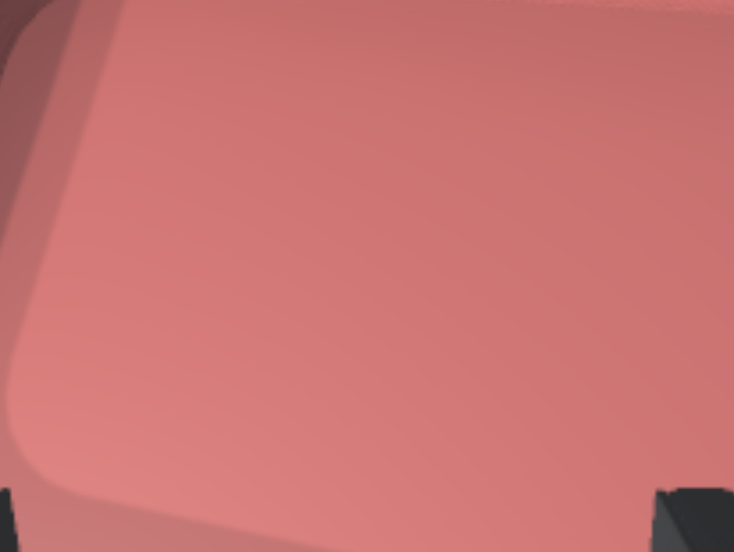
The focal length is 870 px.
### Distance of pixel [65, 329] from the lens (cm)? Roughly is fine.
24

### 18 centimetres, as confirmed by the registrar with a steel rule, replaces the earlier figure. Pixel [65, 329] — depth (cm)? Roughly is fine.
18

